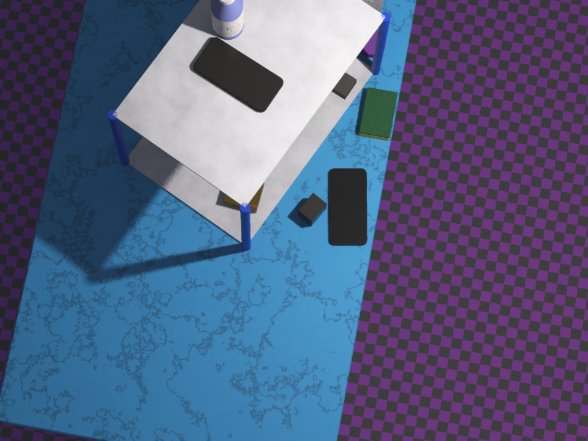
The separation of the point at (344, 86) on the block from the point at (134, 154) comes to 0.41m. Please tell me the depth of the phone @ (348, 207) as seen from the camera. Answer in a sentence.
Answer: The range from the camera to the phone @ (348, 207) is 3.64m.
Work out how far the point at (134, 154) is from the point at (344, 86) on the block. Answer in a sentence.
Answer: As the crow flies, the point at (344, 86) on the block to the point at (134, 154) is 0.41m.
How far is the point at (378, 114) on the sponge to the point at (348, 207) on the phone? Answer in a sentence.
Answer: Taking depth into account, the point at (378, 114) on the sponge and the point at (348, 207) on the phone are 0.18m apart.
